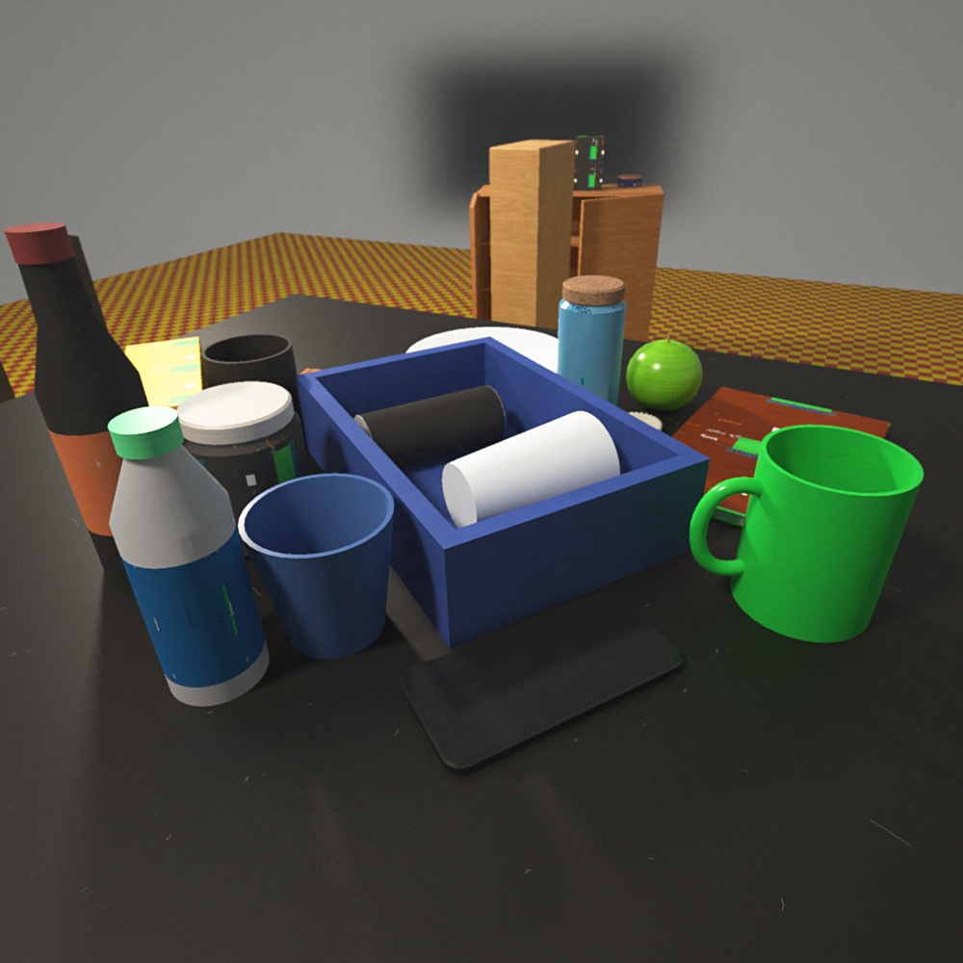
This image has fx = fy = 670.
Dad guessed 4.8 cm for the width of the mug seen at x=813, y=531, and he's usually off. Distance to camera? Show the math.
Actual size ≈ 10.6 cm
Opposite edges: (710, 491), (892, 558)
Size in pixels = √((892 − 710)² + (558 − 491)²) = 194 px
Distance = focal length × actual size ÷ size in pixels = 670 × 10.6 ÷ 194 = 36.6 cm
